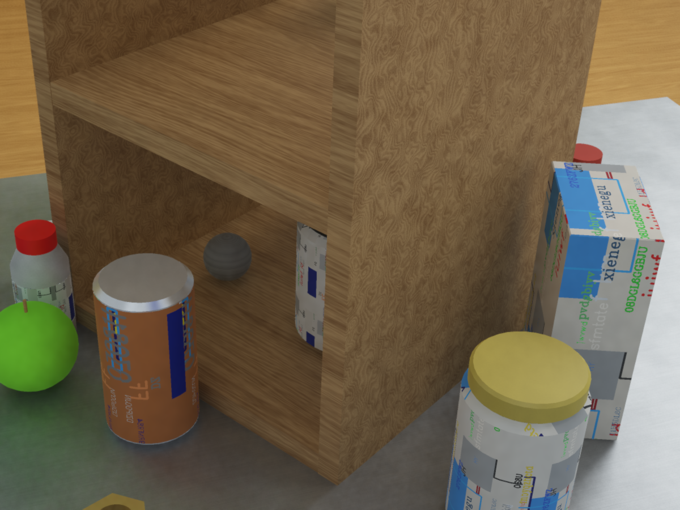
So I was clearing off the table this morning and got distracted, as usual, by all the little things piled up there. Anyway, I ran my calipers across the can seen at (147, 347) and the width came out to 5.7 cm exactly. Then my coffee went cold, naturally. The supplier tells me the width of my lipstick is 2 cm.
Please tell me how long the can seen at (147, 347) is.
11.8 cm
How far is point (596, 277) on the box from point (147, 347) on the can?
26.3 cm
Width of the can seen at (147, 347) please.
5.7 cm
